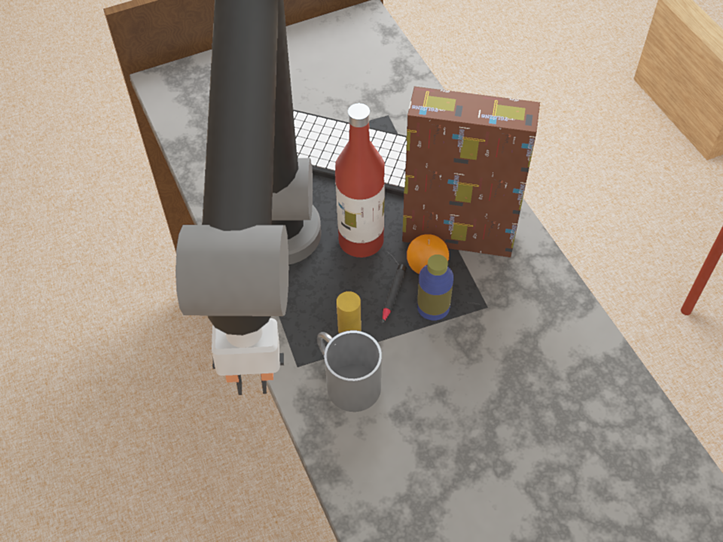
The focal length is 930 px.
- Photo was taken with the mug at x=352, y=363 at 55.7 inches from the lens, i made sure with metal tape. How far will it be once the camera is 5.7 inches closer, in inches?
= 50
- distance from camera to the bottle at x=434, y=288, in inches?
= 54.8
